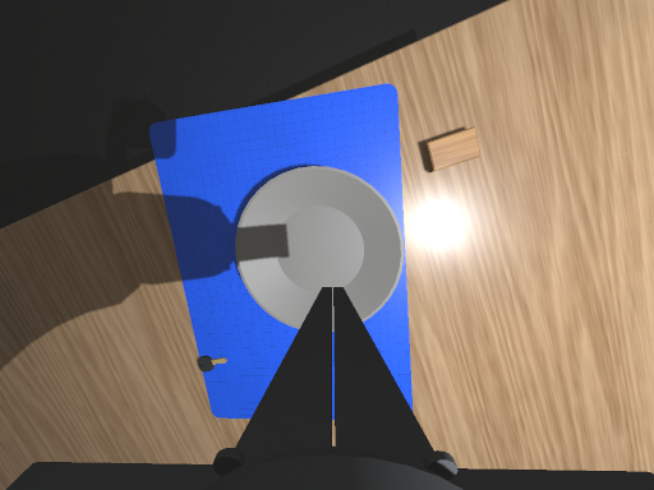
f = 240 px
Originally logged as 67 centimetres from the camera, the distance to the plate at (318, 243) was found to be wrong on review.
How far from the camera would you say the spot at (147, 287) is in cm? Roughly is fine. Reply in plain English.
Estimated at 31 centimetres.
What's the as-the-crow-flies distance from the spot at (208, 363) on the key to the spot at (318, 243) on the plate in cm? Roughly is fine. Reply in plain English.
About 22 centimetres, straight-line.
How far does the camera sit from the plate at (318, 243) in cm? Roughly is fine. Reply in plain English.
The depth is 27 centimetres.
